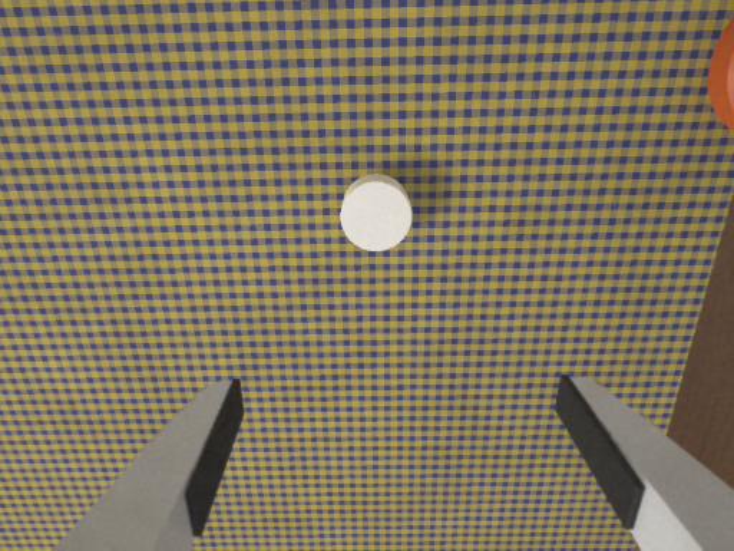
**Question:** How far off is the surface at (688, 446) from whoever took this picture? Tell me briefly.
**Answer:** Estimated at 1275 millimeters.

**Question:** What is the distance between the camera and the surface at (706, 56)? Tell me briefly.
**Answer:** Depth: 284 millimeters.

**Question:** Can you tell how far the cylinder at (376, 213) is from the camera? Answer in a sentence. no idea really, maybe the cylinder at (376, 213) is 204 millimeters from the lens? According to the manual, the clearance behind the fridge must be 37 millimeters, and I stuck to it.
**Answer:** It's roughly 295 millimeters from the lens.

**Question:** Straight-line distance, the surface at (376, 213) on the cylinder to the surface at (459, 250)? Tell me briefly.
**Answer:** Roughly 74 millimeters.

